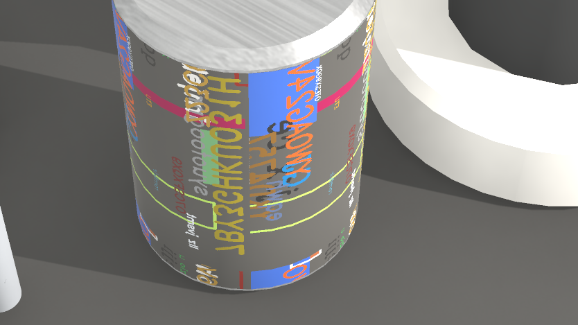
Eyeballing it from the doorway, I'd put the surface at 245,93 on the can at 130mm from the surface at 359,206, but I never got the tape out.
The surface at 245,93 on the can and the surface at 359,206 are 111mm apart.
